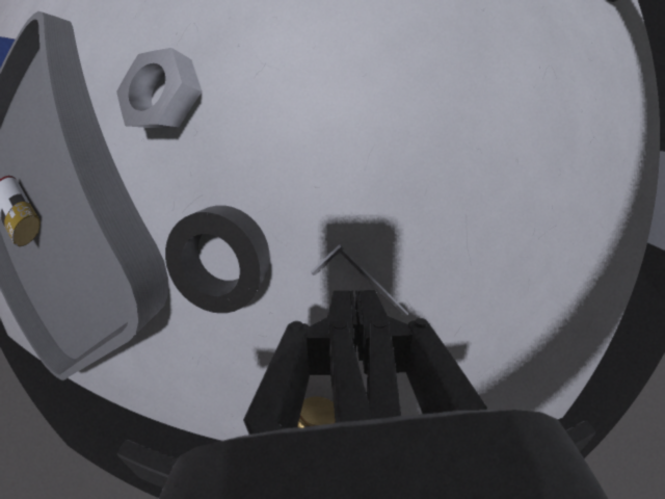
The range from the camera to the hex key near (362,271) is 13 cm.
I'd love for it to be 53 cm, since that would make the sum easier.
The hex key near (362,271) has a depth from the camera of 13 cm.
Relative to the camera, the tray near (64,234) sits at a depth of 13 cm.
